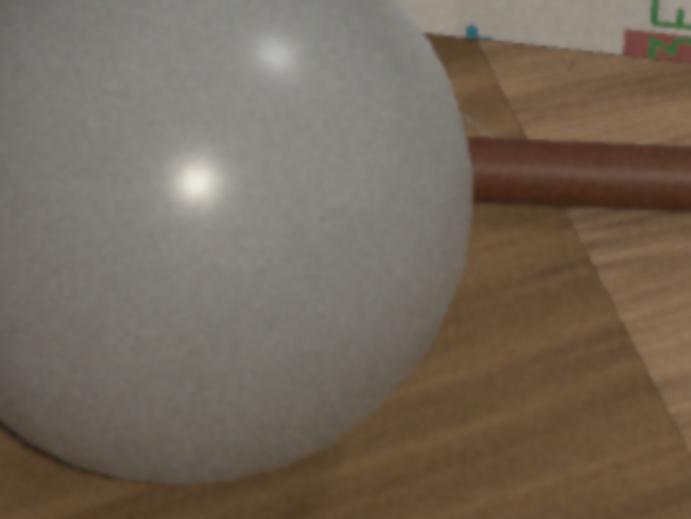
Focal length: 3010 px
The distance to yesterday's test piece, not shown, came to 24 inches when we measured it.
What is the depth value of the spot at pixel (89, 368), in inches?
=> 12.6 inches from the camera.
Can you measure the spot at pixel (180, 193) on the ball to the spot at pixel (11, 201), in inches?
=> Somewhere around 0.7 inches.
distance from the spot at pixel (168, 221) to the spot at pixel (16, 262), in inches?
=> Looks like 0.7 inches.
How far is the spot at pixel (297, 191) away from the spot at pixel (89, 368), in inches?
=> Roughly 1.2 inches.
